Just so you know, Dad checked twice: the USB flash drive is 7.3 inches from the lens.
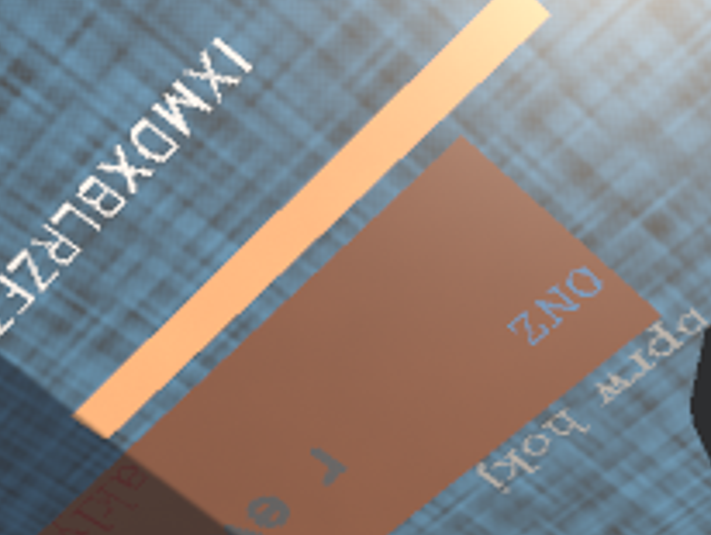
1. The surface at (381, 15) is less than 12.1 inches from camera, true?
yes
